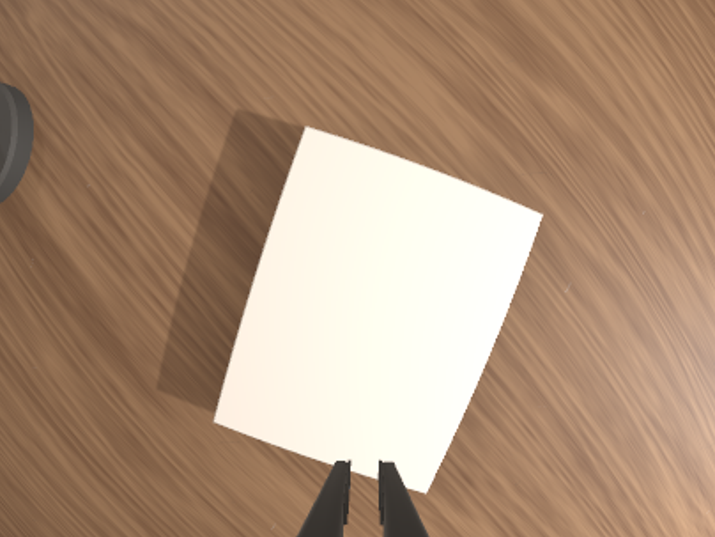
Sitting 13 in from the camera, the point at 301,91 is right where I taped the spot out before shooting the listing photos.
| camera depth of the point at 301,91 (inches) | 13 |
